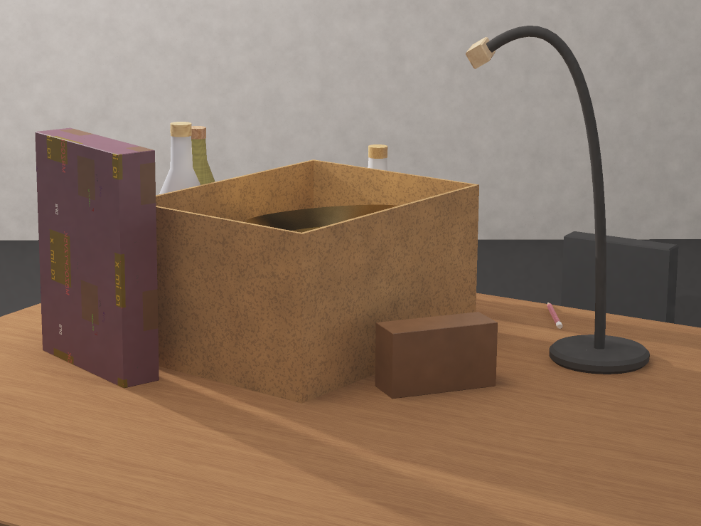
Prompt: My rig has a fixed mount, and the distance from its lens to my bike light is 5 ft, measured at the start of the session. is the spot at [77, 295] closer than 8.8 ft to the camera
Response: yep

